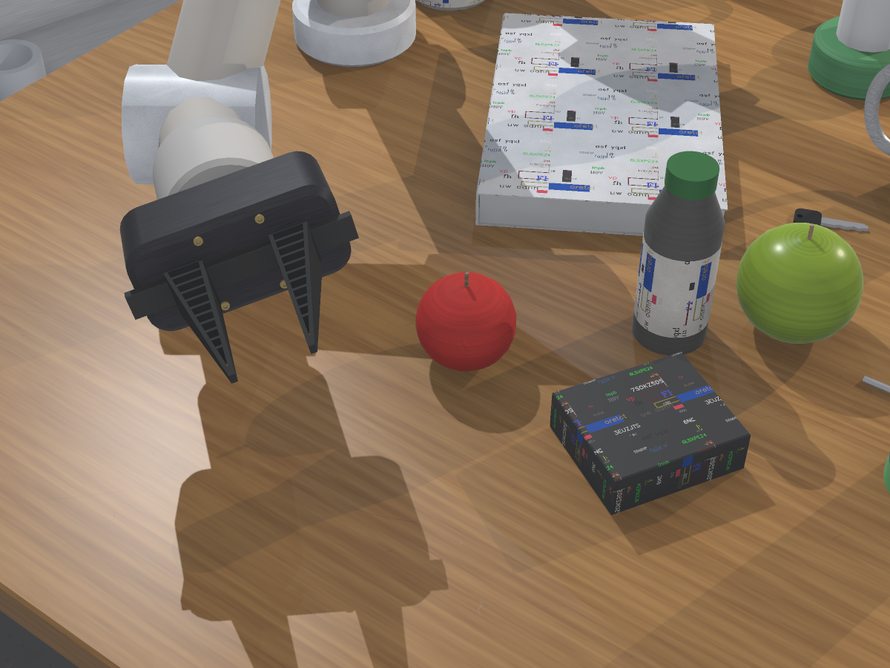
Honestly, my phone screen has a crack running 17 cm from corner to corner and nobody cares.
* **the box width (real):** 9 cm.
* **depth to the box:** 76 cm.
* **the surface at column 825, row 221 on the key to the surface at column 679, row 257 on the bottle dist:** 20 cm.
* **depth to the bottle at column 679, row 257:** 80 cm.
